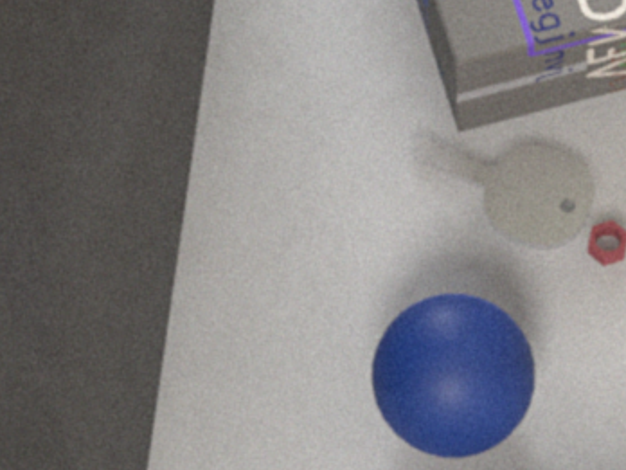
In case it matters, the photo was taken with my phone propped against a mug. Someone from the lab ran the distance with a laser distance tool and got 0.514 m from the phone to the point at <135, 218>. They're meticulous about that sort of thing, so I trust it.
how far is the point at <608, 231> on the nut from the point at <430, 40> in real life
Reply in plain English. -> Straight line: 0.06 m.
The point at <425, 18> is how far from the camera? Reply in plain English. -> That's 0.583 m.
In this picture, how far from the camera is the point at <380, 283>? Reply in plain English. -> That's 0.564 m.
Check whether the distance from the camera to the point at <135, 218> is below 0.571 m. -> Yes.
